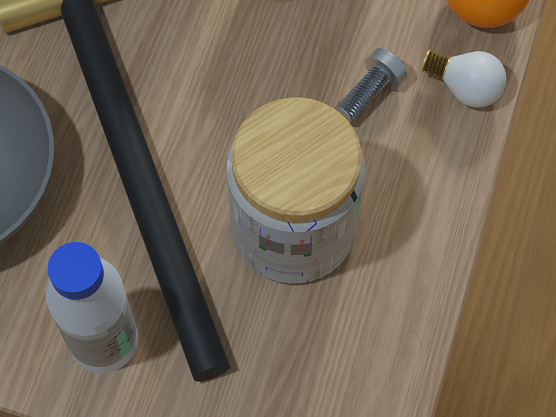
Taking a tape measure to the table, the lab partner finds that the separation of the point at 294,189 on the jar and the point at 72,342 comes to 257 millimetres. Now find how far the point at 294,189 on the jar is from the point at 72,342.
It comes to 257 millimetres.
